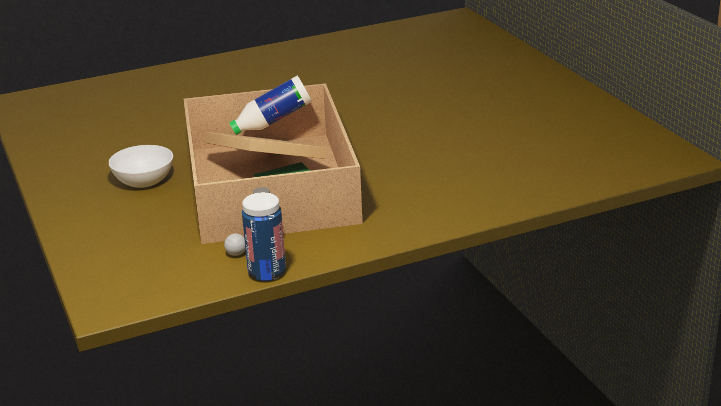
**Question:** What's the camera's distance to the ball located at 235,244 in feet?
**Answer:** approximately 6.6 feet

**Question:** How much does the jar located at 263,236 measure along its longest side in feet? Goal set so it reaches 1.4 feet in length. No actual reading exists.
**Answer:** approximately 0.5 feet

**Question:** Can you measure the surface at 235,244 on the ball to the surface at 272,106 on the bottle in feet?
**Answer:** approximately 1.3 feet

